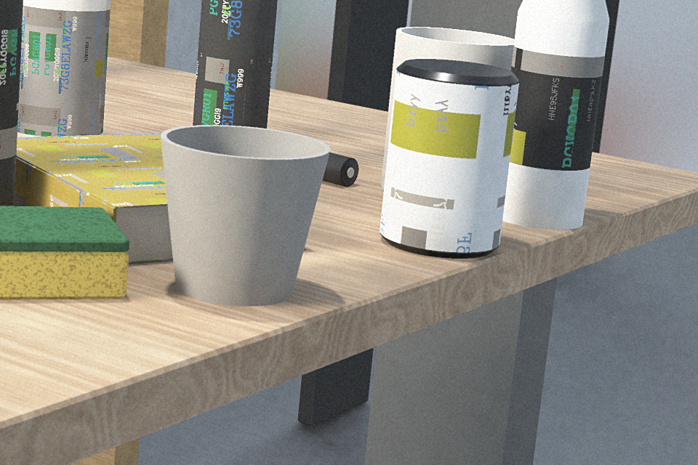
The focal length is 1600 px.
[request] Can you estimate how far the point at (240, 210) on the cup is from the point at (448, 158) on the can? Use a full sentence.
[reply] A string stretched from the point at (448, 158) on the can to the point at (240, 210) on the cup would measure 18.3 centimetres.
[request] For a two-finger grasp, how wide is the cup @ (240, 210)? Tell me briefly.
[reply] The width of the cup @ (240, 210) is 7.3 centimetres.
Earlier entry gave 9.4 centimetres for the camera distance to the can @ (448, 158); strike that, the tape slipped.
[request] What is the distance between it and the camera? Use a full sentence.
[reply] Seen from the camera, the can @ (448, 158) lies at a depth of 93.7 centimetres.
